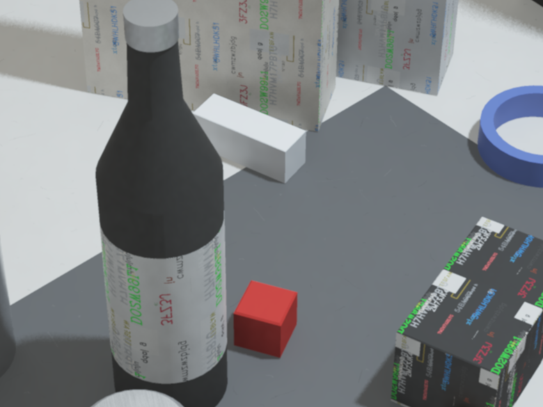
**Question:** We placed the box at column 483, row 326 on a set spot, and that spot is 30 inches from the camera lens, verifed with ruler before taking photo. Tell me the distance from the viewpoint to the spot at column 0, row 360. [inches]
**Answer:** 31.4 inches

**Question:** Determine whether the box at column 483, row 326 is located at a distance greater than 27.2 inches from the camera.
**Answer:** Yes

